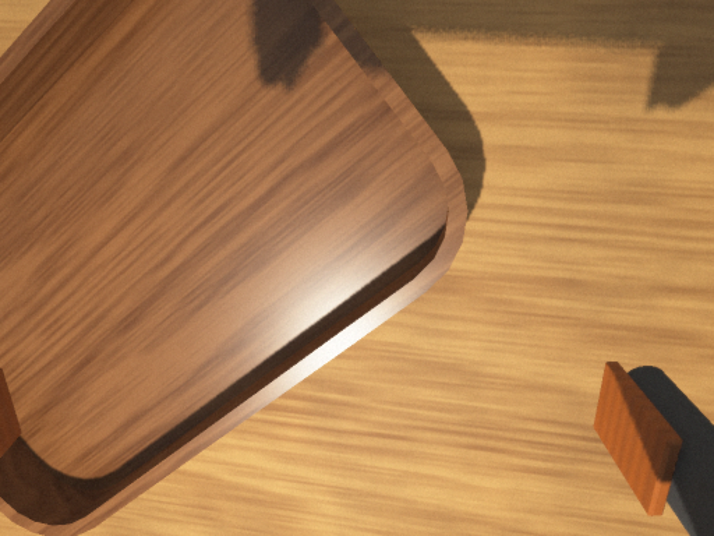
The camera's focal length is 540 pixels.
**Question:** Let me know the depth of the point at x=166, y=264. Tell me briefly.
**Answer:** Relative to the camera, the point at x=166, y=264 sits at a depth of 23.3 cm.

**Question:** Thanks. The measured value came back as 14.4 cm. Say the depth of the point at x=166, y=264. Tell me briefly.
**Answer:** Relative to the camera, the point at x=166, y=264 sits at a depth of 14.4 cm.

